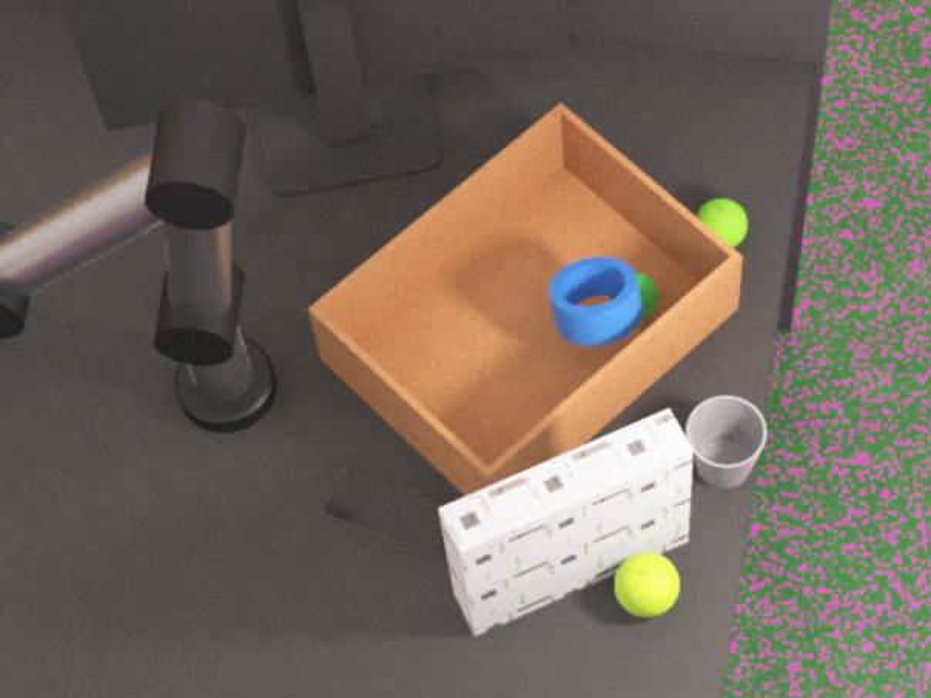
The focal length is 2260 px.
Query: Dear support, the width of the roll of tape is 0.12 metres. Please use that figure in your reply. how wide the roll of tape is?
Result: 0.12 metres
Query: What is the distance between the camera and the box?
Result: Roughly 2.85 metres
